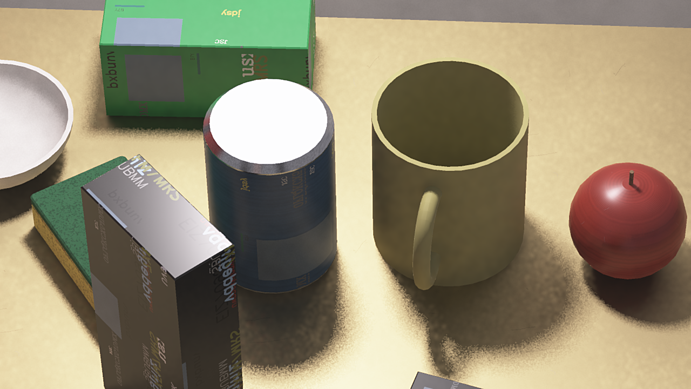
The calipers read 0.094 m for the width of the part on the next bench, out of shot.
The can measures 0.07 m across.
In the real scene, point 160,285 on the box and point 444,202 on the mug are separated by 0.21 m, point to point.
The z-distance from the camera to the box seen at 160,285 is 1.55 m.
